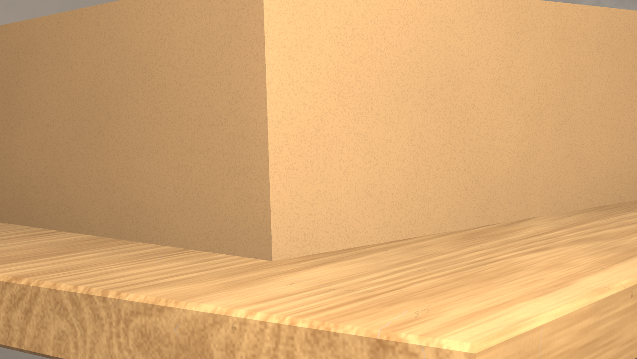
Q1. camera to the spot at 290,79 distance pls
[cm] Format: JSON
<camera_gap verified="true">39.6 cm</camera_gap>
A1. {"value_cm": 39.6}

